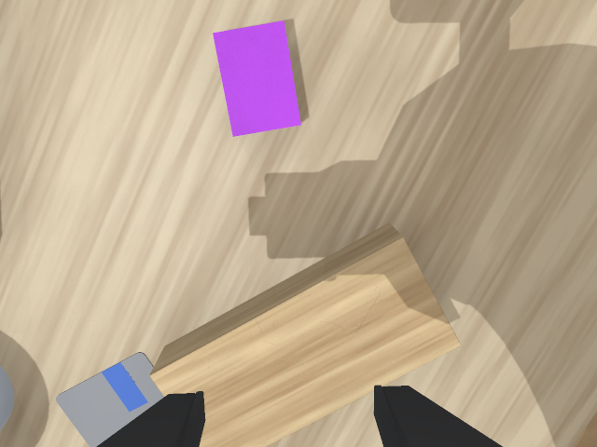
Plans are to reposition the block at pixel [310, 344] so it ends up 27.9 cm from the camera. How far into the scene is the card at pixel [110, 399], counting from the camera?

It's 26.4 cm away.

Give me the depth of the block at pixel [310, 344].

The depth is 22.8 cm.

